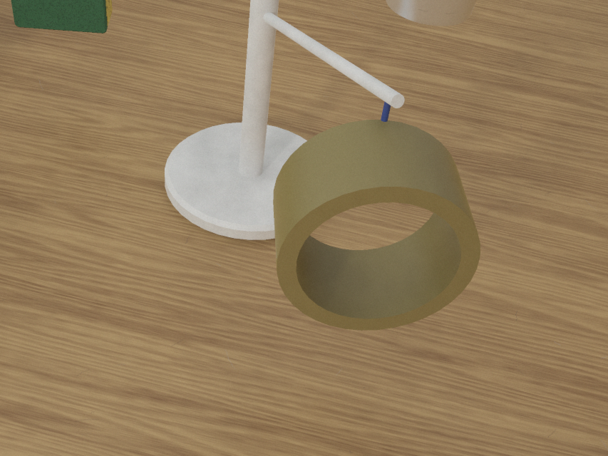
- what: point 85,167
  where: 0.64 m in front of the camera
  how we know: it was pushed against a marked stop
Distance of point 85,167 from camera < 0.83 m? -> Yes.
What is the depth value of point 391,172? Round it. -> ~0.37 m.
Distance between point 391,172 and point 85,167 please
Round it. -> ~0.34 m.
